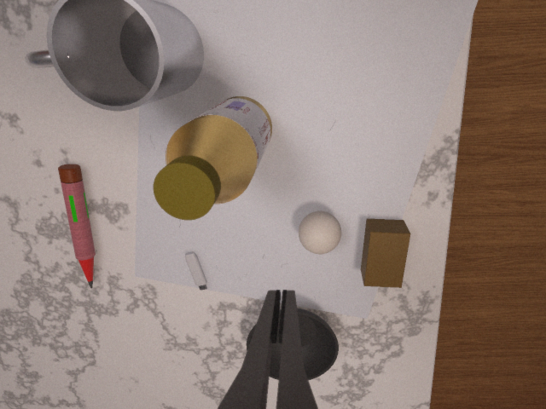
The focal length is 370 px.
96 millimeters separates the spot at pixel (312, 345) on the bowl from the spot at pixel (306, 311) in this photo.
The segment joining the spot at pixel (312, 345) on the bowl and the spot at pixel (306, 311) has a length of 96 millimeters.
